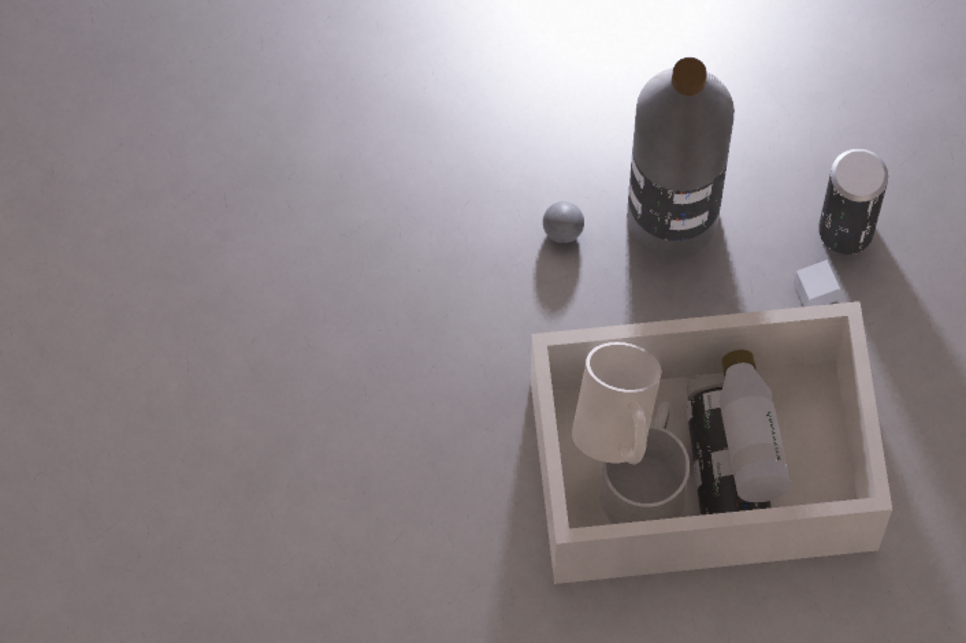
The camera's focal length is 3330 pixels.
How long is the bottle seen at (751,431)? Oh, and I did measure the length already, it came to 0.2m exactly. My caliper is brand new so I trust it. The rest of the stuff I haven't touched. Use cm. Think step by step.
True span = 20.0 cm (from the question)
So the length is 20.0 cm.
